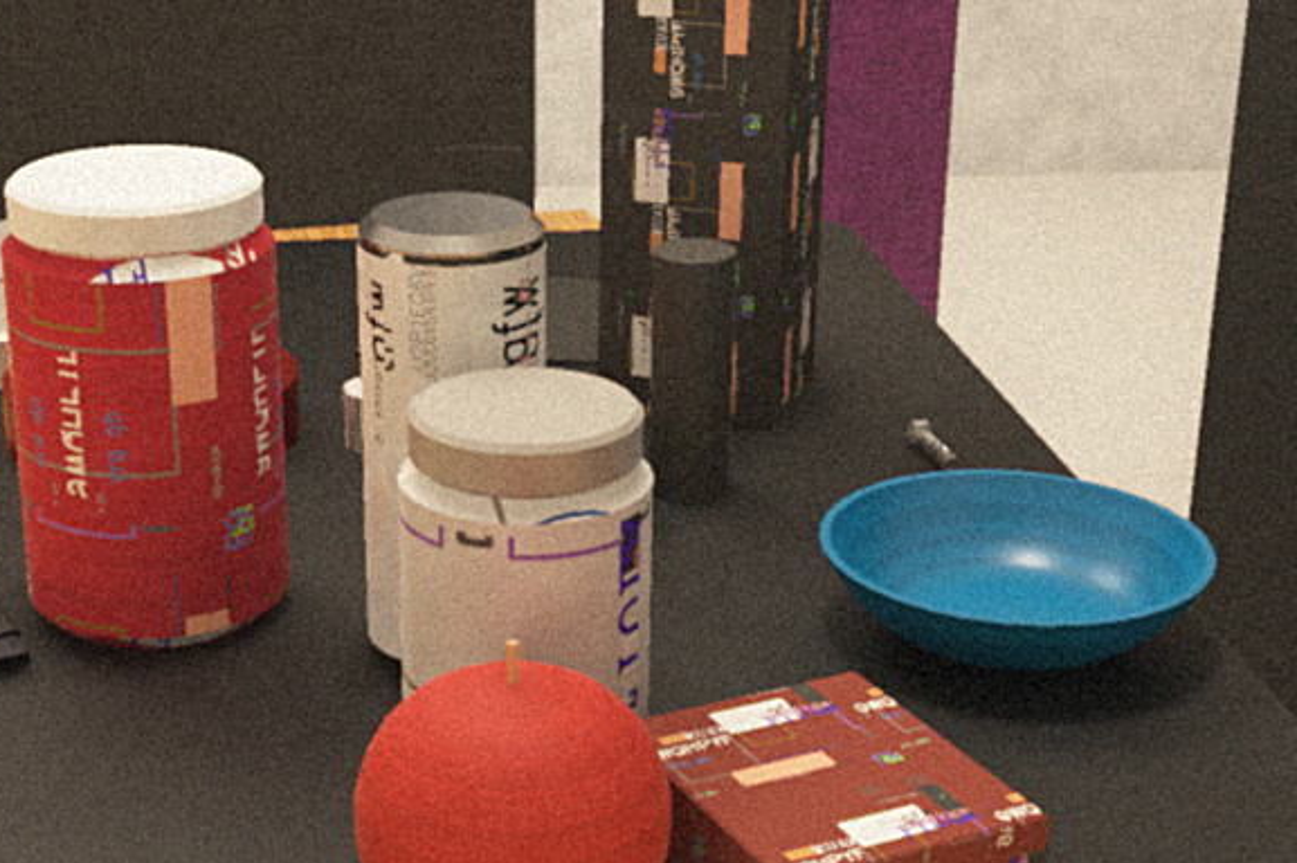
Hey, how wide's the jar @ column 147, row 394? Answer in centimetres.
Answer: I'd put it at 8 centimeters.
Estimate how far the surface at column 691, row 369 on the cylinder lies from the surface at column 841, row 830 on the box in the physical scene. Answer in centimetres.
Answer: Close to 27 centimeters.
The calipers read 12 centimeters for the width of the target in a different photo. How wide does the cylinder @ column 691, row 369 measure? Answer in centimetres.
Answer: Looks like 3 centimeters.
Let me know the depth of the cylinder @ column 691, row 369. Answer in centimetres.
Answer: 82 centimeters.
